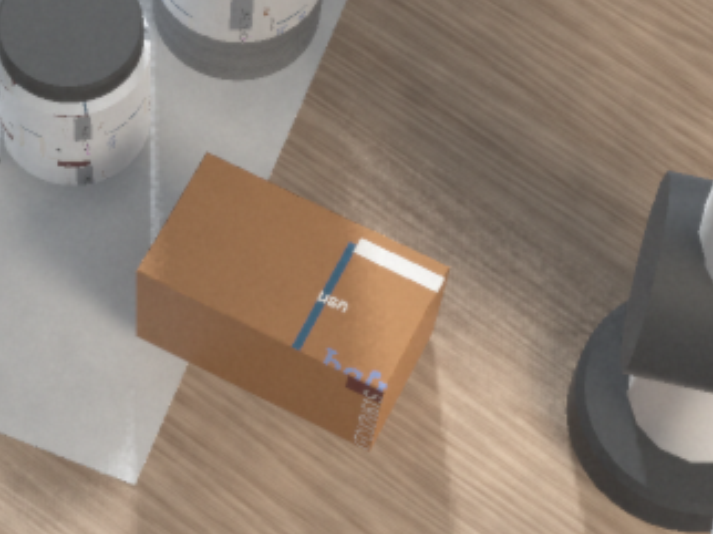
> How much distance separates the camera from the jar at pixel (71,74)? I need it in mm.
1168 millimetres
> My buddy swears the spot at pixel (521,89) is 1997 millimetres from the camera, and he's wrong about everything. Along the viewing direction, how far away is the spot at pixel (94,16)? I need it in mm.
1182 millimetres
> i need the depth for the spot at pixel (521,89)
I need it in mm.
1300 millimetres
